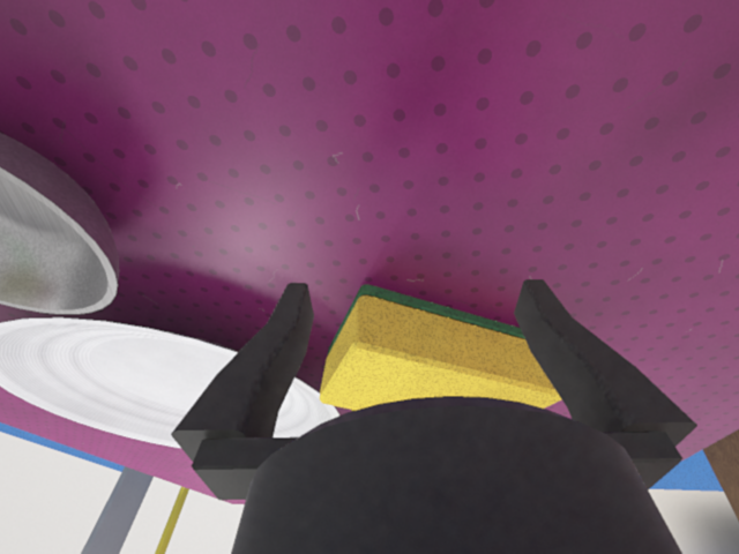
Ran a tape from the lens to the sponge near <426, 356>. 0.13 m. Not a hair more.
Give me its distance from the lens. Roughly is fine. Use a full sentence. The camera sees the sponge near <426, 356> at a depth of 0.13 m.
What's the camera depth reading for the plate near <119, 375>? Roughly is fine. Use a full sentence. The distance from the camera to the plate near <119, 375> is 0.23 m.
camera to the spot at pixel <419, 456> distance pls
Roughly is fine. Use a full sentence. The scene depth at the spot at pixel <419, 456> is 0.03 m.
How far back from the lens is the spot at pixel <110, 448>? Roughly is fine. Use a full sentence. The distance between the lens and the spot at pixel <110, 448> is 0.4 m.
